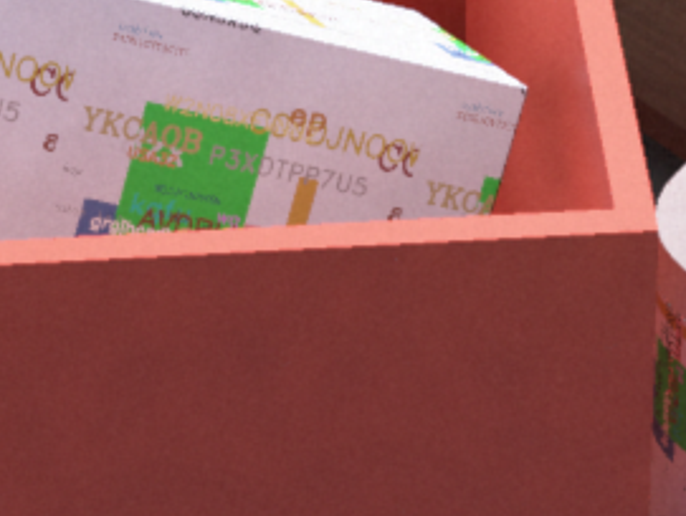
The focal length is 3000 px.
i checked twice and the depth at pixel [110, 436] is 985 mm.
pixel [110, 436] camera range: 985 mm
